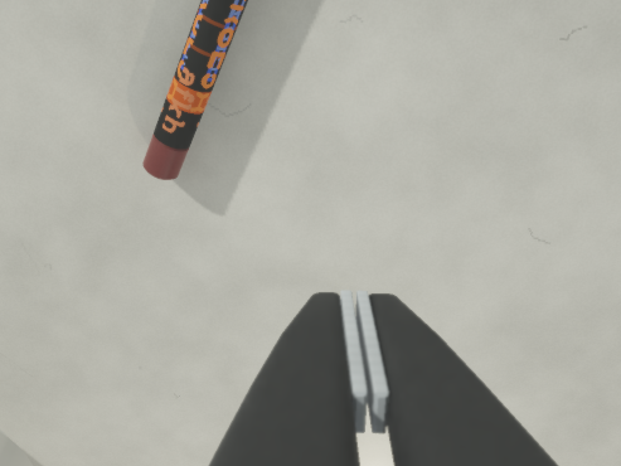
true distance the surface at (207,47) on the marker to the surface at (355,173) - 2.9 in
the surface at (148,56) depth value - 8.4 in
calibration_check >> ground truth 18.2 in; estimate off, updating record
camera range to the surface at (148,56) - 18.2 in
